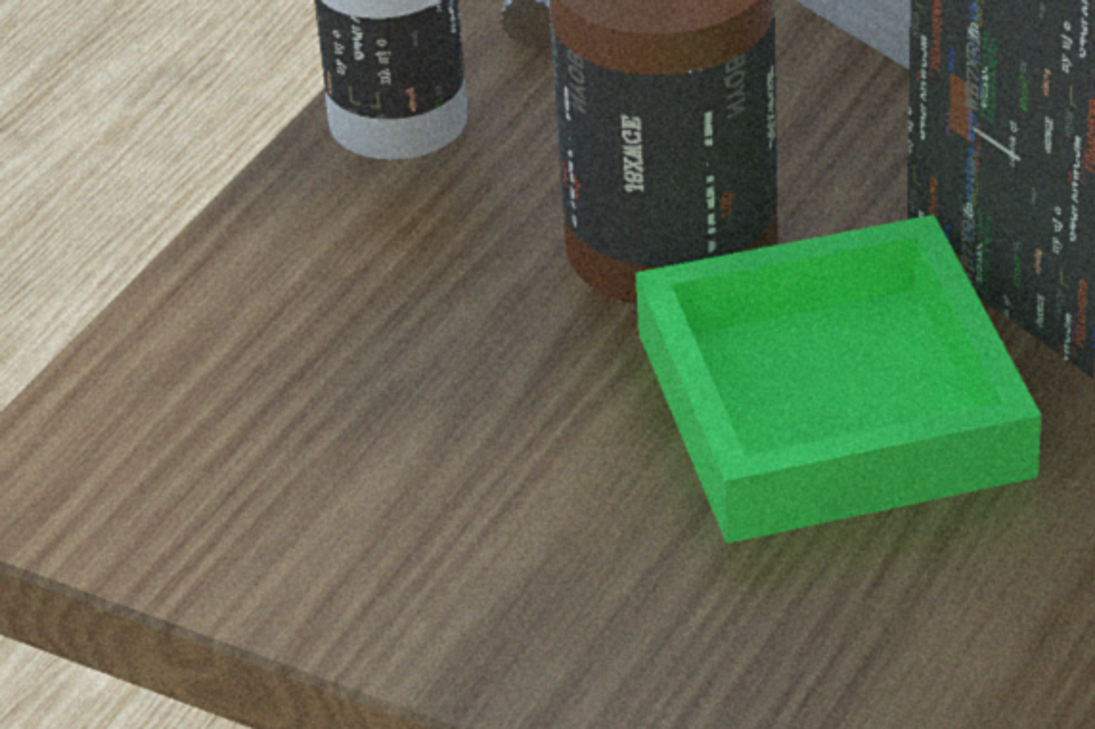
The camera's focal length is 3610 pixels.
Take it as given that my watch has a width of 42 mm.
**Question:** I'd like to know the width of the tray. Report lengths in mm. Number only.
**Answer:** 92

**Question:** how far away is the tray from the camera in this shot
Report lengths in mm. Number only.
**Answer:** 1013

